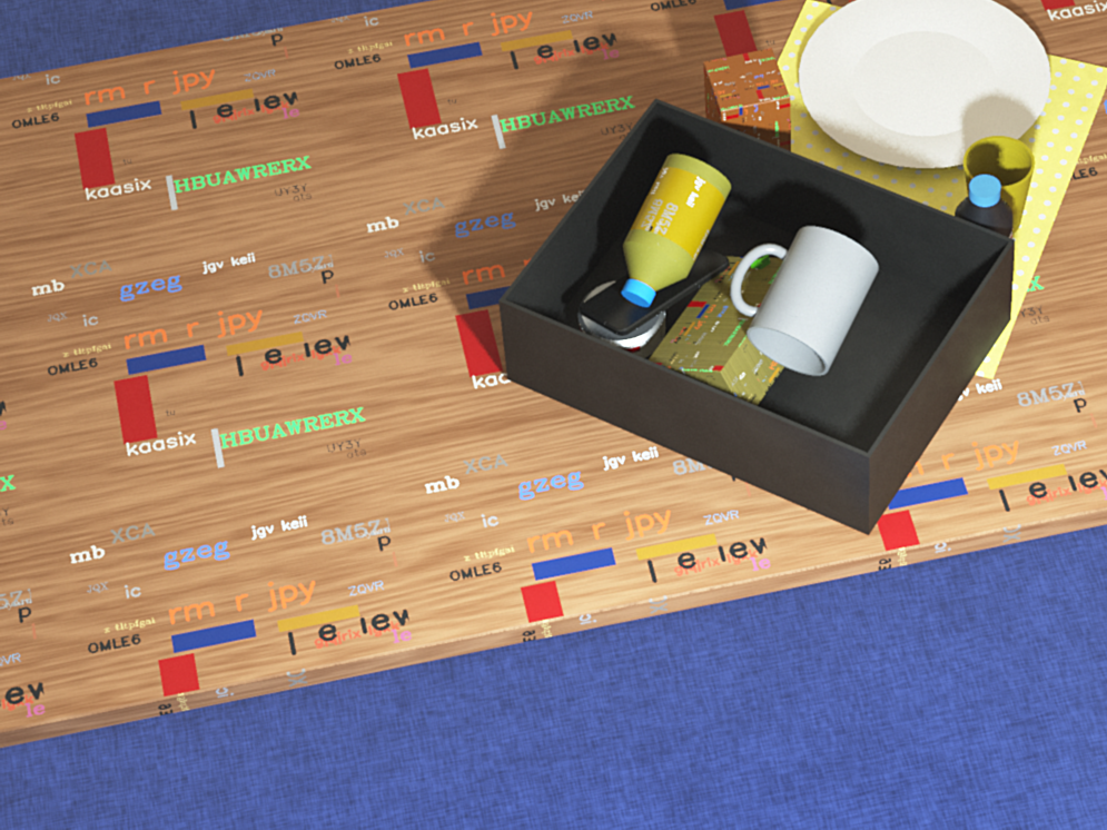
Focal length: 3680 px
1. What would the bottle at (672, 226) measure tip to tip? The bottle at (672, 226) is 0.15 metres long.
0.15 metres
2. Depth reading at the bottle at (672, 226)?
3.49 metres
